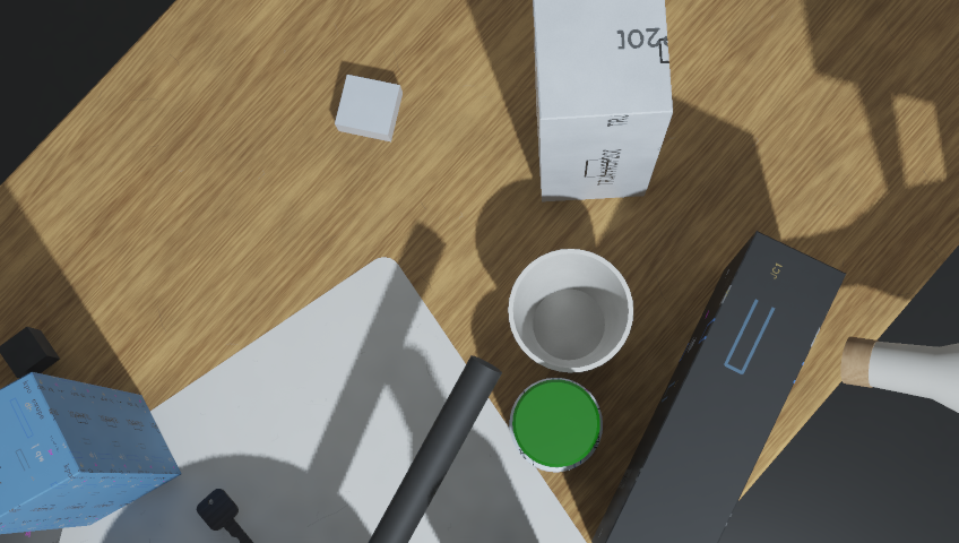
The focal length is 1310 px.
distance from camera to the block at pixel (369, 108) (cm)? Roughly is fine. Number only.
95
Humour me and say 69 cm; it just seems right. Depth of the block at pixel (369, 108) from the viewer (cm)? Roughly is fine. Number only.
95
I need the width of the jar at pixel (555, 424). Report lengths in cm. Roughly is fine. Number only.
6
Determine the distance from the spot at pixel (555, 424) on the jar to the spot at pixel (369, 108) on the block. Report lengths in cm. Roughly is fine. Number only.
28
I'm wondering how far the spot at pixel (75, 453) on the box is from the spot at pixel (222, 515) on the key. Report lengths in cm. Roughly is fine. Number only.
20
